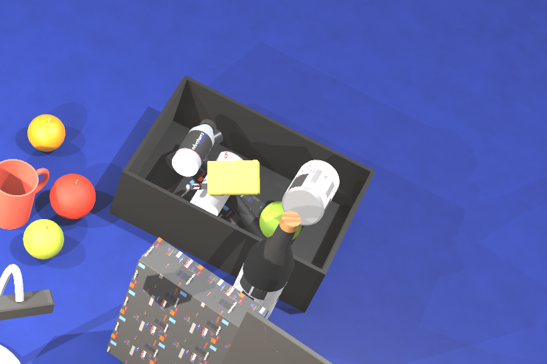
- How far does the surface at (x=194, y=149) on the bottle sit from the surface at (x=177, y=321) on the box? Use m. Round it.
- 0.4 m
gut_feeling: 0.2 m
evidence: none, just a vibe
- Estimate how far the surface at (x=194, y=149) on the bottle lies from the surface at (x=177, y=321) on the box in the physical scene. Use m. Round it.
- 0.4 m
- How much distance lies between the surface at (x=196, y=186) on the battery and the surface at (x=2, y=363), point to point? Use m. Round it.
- 0.5 m
